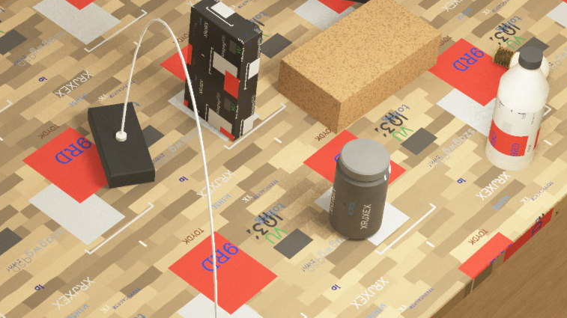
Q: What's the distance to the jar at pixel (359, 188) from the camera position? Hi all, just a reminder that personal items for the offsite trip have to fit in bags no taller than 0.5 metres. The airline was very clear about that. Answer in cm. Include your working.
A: Actual size ≈ 13.0 cm
Edge pixels: (351, 237), (368, 139)
Size in pixels = √((368 - 351)² + (237 - 139)²) = 99 px
Focal length ≈ 2160 px
Depth = focal length · actual size / size in pixels = 2160 · 13.0 / 99 = 283.6 cm
